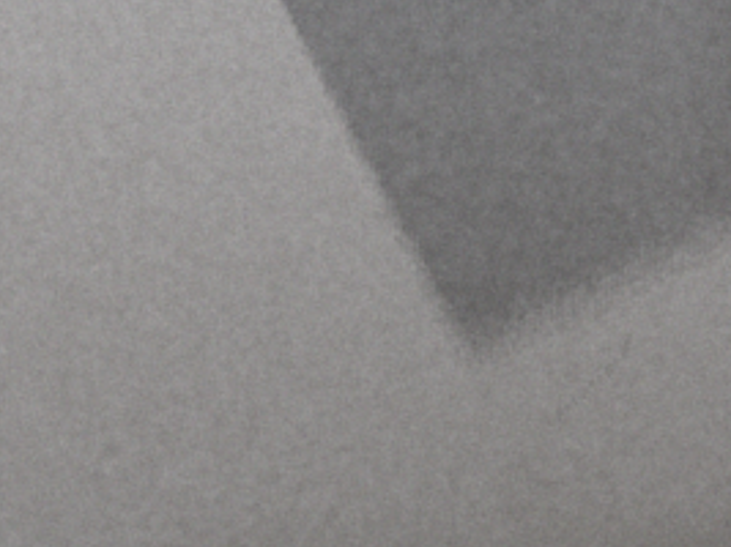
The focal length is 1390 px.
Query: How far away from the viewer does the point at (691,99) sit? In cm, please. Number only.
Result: 13.6
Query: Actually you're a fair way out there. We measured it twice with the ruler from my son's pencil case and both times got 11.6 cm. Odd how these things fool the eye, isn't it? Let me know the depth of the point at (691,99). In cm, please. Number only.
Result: 11.6
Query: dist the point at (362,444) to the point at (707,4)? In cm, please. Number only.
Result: 4.5
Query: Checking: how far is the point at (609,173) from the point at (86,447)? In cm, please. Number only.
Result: 4.7
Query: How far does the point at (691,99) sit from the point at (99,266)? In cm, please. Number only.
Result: 4.9
